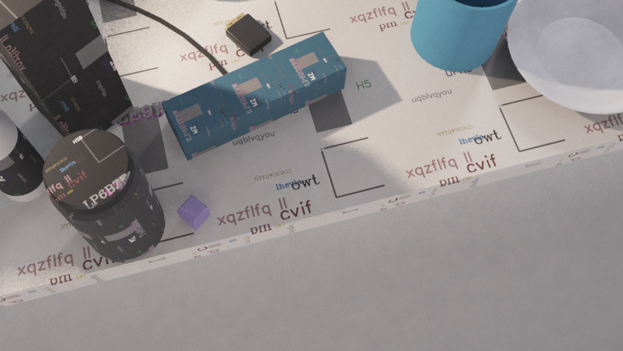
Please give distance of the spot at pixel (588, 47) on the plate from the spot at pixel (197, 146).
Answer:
About 41.6 cm.
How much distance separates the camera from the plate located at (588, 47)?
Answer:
Depth: 70.6 cm.
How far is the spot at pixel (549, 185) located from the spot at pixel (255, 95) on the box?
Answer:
Around 85.5 cm.
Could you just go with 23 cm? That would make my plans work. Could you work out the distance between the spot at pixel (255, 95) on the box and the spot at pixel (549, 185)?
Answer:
Approximately 85.5 cm.
